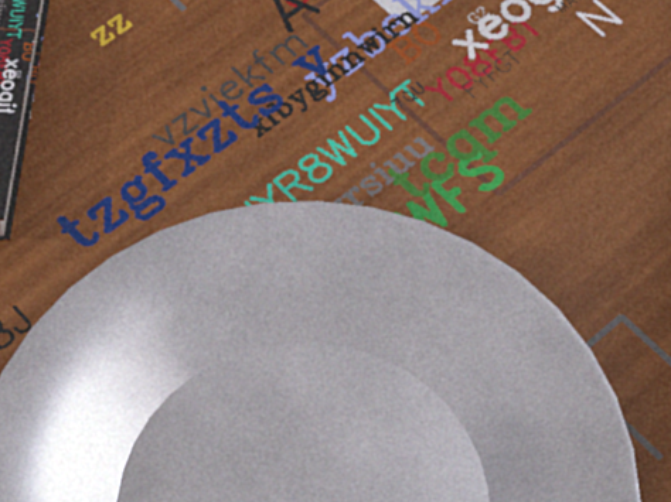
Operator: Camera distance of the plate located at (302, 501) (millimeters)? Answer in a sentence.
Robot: The plate located at (302, 501) is at a depth of 572mm.
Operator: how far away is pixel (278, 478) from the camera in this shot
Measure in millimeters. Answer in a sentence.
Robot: Seen from the camera, pixel (278, 478) lies at a depth of 576mm.
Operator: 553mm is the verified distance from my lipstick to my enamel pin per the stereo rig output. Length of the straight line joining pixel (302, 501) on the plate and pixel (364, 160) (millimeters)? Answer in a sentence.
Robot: A straight line from pixel (302, 501) on the plate to pixel (364, 160) would be 125mm long.
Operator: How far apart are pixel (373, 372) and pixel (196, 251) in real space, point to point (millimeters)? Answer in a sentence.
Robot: Taking depth into account, pixel (373, 372) and pixel (196, 251) are 67mm apart.
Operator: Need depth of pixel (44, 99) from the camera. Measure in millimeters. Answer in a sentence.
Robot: Pixel (44, 99) sits 649mm from the camera.
